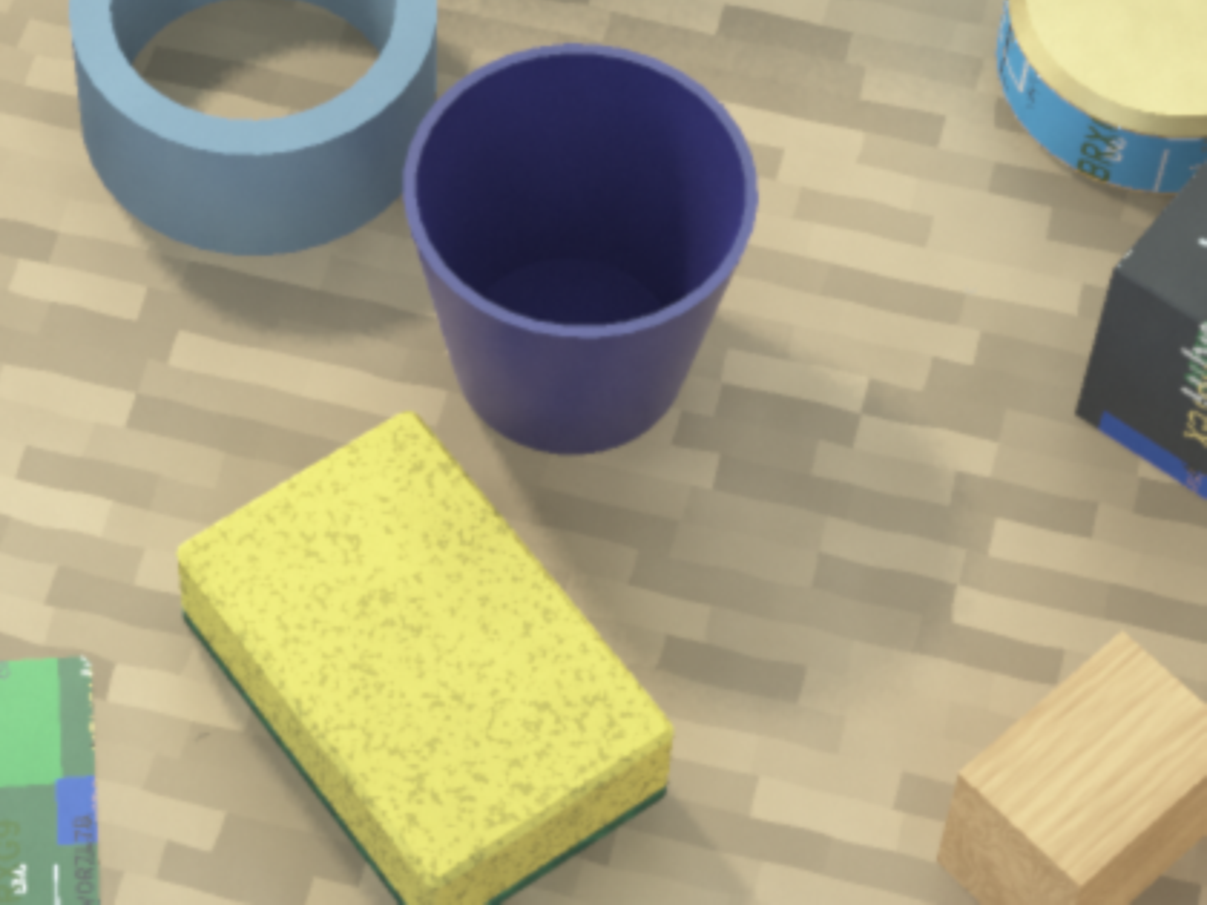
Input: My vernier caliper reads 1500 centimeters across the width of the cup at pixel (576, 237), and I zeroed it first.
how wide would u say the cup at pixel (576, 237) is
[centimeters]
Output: I think there's been a mix-up: it looks like 8.4 centimeters, not 1500 centimeters.
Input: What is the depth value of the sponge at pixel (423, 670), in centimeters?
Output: 100.4 centimeters.
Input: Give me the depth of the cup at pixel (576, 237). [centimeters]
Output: 110 centimeters.
